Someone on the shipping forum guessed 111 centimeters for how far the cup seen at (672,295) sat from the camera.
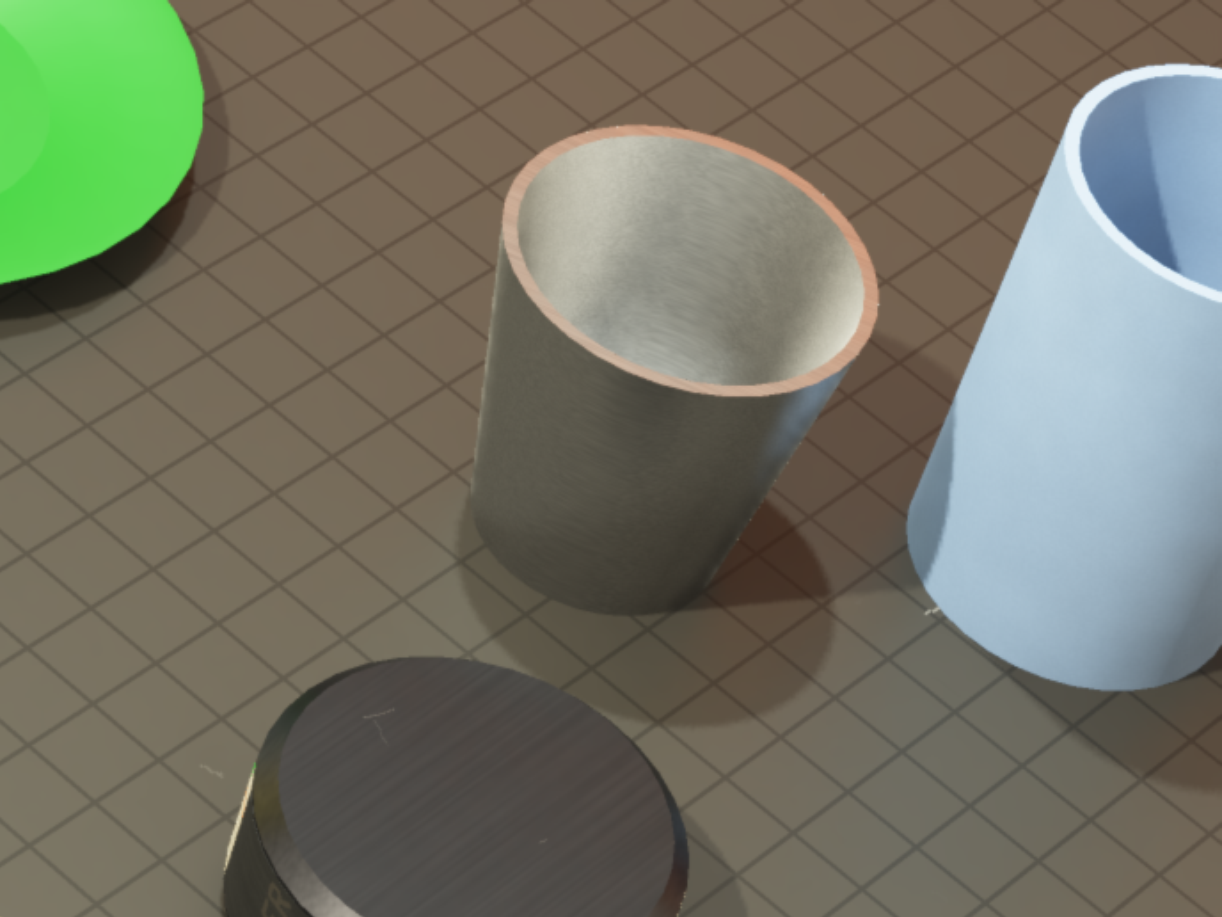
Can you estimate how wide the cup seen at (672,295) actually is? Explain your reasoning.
Depth ≈ 114.9 cm
Endpoints: (488, 353), (832, 393)
Apparent size = √((832 − 488)² + (393 − 353)²) = 346 px
Focal length ≈ 5770 px
Actual size = depth × apparent size / focal length = 114.9 × 346 / 5770 = 6.9 cm
